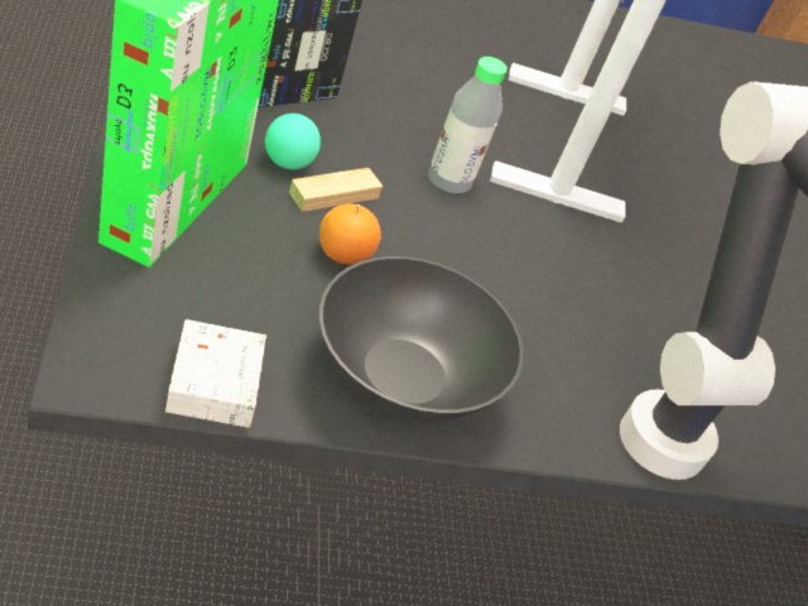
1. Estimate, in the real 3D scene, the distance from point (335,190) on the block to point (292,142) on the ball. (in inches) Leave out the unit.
2.7
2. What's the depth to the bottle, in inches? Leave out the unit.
42.9
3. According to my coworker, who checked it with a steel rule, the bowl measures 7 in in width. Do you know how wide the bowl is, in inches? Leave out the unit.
7
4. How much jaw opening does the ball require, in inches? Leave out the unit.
2.3
